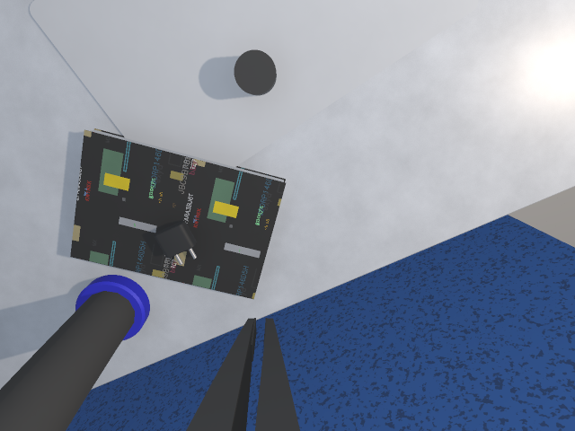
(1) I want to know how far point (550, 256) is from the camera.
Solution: 70.2 cm
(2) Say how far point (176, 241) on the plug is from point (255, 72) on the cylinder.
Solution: 20.9 cm
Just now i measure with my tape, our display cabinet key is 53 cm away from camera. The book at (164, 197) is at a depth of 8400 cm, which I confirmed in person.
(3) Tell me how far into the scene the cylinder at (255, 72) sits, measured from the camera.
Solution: 37.8 cm
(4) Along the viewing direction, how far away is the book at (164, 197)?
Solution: About 43.2 cm, going by the photo. Is 8400 cm a typo?
